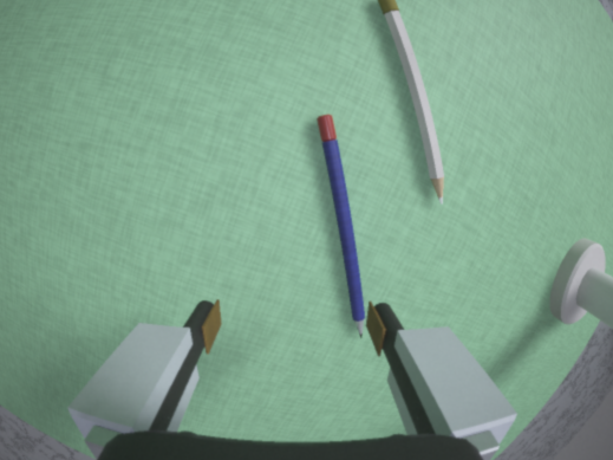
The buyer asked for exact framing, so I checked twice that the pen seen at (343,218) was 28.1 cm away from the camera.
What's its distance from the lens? 28.1 cm
